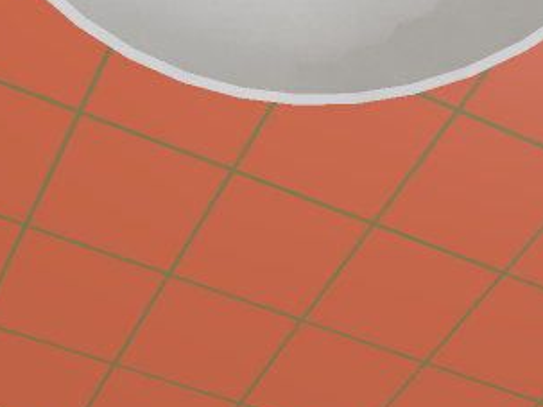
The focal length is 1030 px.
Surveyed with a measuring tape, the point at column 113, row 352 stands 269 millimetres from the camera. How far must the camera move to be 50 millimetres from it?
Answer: That comes to 219 millimetres.
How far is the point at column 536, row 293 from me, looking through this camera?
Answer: The camera is 256 millimetres from the point at column 536, row 293.
